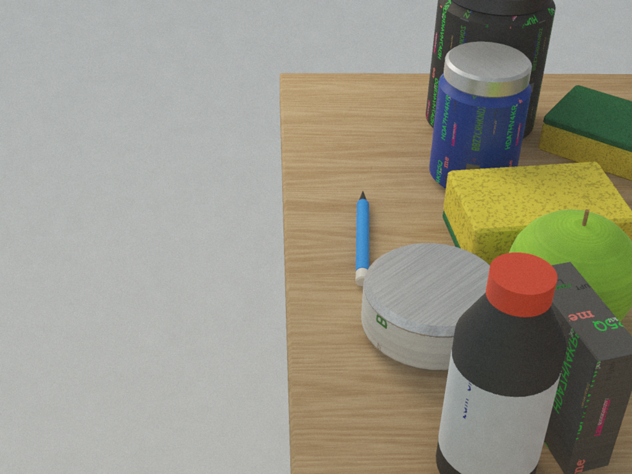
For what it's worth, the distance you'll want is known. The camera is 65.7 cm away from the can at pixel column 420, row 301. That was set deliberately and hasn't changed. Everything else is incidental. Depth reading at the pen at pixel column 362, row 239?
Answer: ~76.2 cm
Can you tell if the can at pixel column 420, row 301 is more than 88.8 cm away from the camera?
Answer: no
